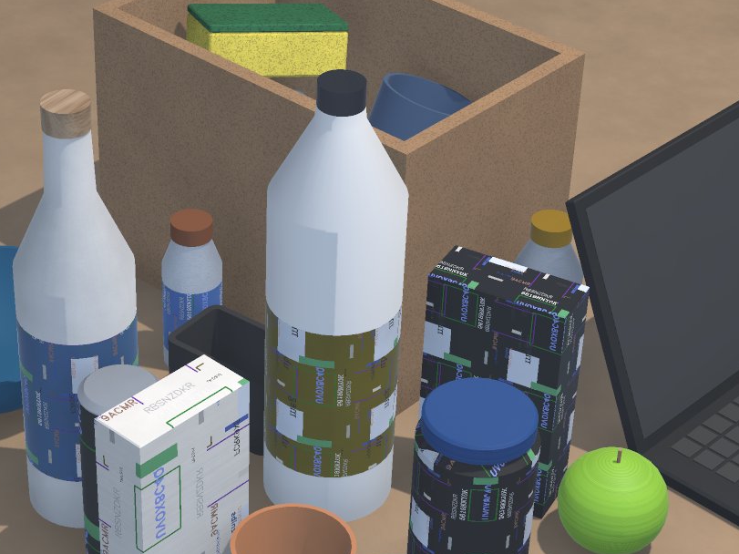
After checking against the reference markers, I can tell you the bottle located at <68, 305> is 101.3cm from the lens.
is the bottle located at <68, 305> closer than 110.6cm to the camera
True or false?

true

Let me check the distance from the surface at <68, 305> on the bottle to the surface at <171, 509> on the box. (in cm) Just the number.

12.4

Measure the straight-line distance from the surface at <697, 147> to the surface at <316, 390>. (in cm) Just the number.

28.8

